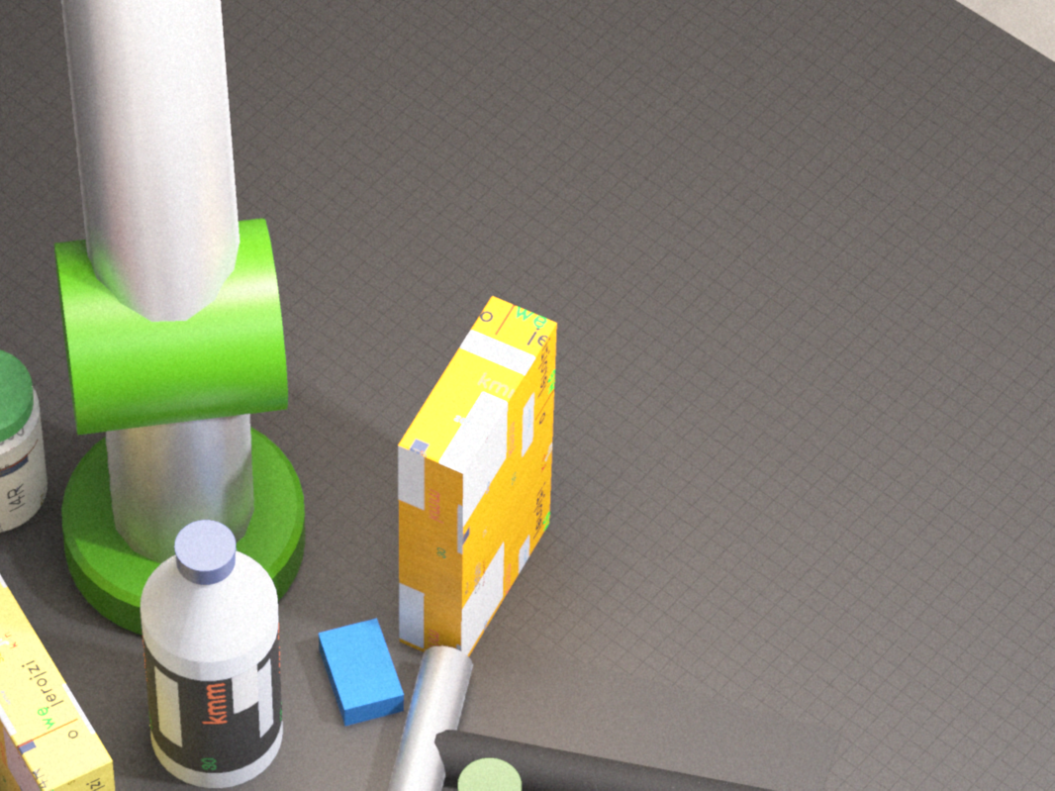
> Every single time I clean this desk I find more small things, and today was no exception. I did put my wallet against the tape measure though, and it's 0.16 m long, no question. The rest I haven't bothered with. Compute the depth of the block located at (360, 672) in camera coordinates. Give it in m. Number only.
2.71
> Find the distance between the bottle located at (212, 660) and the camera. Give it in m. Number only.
2.58
